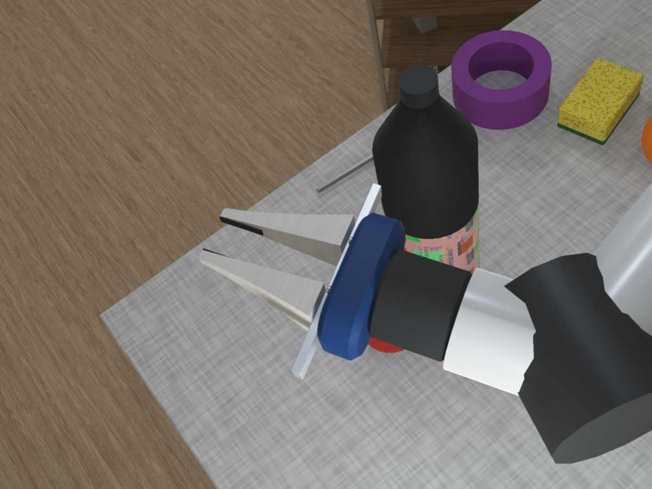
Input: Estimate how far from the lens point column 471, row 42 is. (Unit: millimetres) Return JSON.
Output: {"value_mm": 977}
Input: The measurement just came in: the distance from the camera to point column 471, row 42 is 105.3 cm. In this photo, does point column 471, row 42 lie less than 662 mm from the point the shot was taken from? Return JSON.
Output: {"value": false}
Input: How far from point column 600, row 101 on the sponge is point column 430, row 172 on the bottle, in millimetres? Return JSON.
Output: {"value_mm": 400}
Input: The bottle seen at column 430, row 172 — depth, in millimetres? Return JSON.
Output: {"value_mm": 692}
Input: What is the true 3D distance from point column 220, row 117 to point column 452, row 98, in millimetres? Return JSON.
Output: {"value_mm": 1491}
